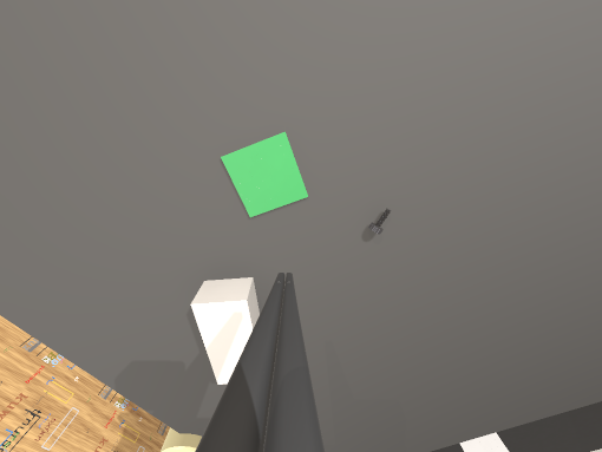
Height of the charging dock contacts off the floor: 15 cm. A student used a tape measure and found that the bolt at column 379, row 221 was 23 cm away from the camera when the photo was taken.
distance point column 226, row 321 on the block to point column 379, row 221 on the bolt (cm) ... 20
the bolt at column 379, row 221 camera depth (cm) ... 23
